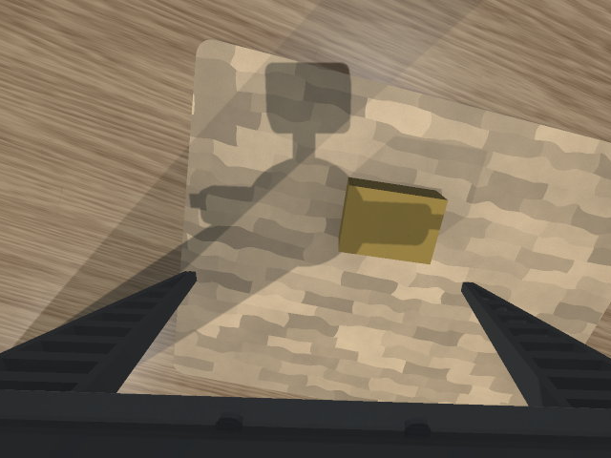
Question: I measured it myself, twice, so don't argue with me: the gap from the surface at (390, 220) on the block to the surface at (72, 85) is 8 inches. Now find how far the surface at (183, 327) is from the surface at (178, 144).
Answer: 5.4 inches

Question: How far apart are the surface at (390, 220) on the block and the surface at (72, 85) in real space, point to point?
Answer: 8 inches

